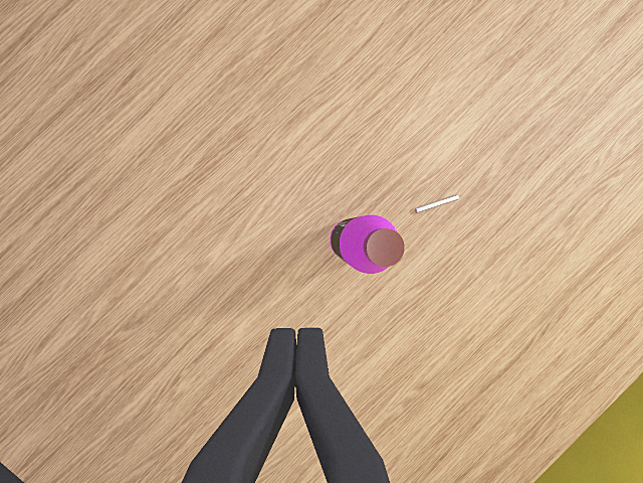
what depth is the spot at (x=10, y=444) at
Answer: The spot at (x=10, y=444) sits 391 millimetres from the camera.
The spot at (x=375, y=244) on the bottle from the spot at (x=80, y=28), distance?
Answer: The distance from the spot at (x=375, y=244) on the bottle to the spot at (x=80, y=28) is 444 millimetres.
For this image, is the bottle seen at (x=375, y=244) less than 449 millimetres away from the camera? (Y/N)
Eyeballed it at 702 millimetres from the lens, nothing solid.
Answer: Y
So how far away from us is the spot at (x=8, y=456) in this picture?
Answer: The camera sees the spot at (x=8, y=456) at a depth of 392 millimetres.
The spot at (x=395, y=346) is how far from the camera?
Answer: The depth of the spot at (x=395, y=346) is 419 millimetres.
